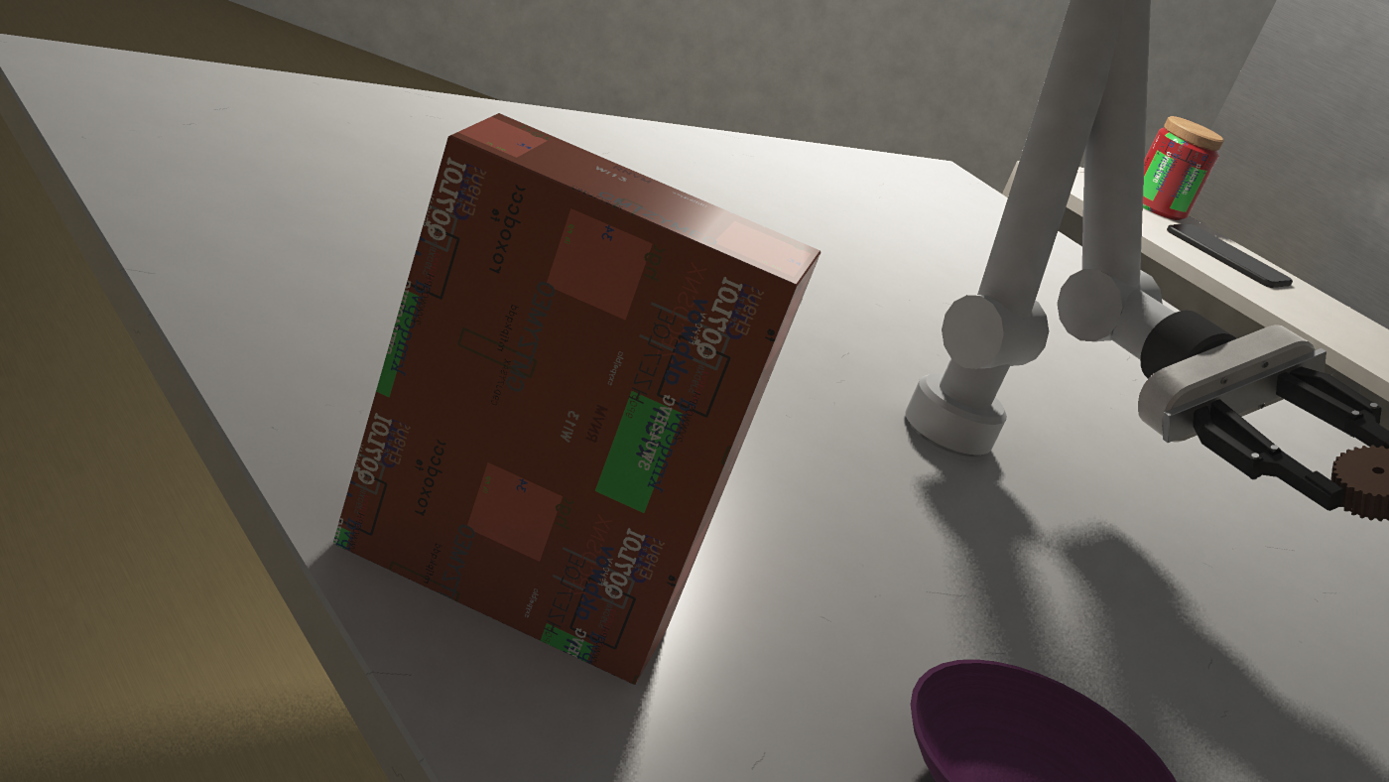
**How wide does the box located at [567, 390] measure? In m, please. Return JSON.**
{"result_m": 0.172}

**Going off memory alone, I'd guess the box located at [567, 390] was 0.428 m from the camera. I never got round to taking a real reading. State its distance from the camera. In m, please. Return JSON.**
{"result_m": 0.697}

